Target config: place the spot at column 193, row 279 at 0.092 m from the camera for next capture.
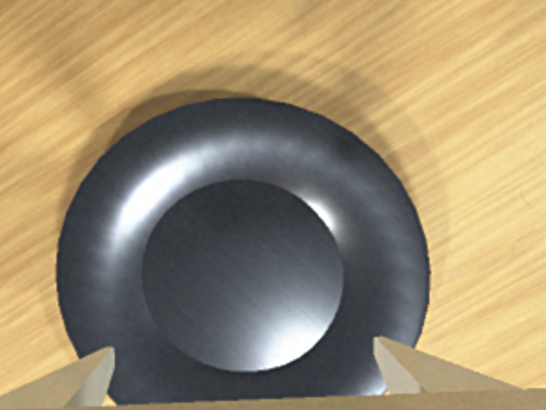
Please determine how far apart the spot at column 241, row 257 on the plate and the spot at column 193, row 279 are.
Roughly 0.026 m in a straight line.
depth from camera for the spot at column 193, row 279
About 0.236 m.
